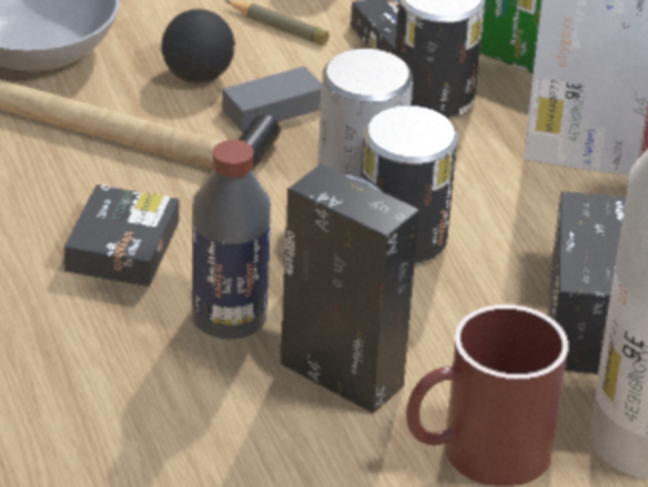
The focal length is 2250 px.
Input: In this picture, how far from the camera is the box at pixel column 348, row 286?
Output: 163 cm
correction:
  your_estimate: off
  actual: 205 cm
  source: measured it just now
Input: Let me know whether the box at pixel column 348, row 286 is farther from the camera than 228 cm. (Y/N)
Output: N
